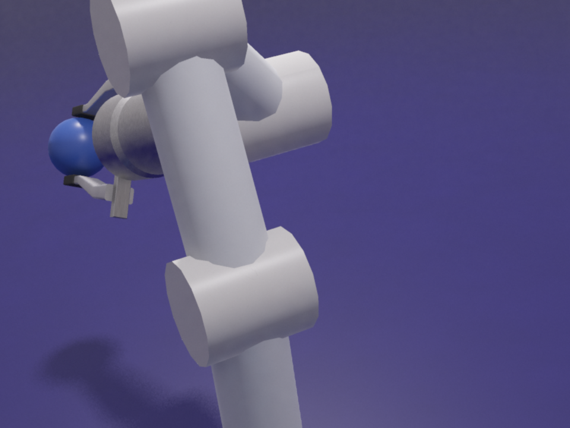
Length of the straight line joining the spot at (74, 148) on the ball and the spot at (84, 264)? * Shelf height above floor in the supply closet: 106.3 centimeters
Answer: roughly 22.3 centimeters
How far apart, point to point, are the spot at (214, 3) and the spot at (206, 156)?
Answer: That's roughly 7.7 centimeters.
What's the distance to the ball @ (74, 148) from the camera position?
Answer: Approximately 75.9 centimeters.
